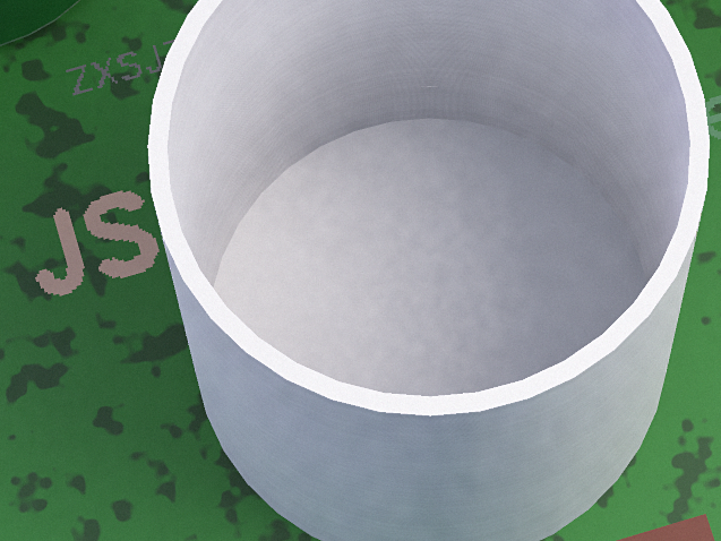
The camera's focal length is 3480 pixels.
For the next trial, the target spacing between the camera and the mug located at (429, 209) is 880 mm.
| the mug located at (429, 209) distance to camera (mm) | 641 |
